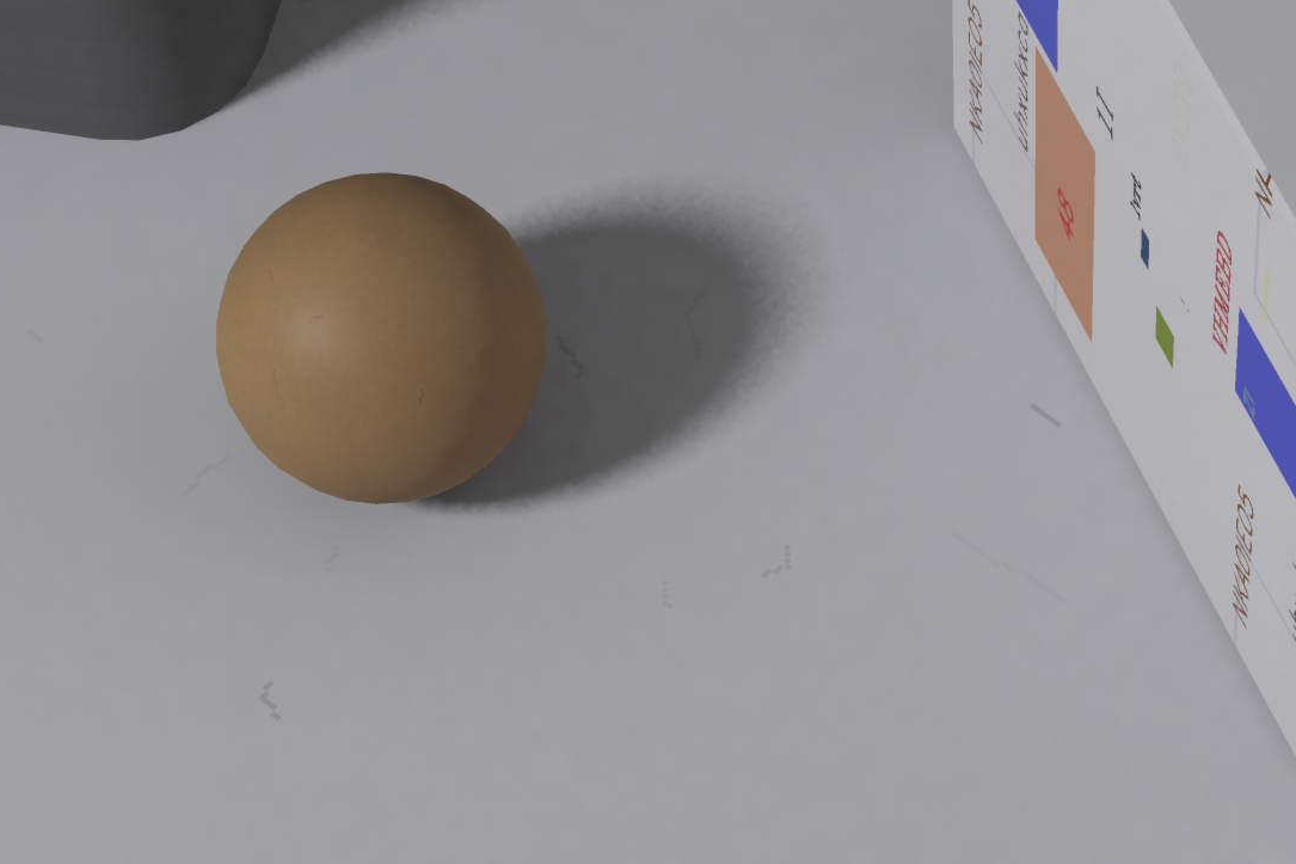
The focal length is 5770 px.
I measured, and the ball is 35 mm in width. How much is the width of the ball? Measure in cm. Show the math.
Actual size = 3.5 cm (as stated)
So the width is 3.5 cm.
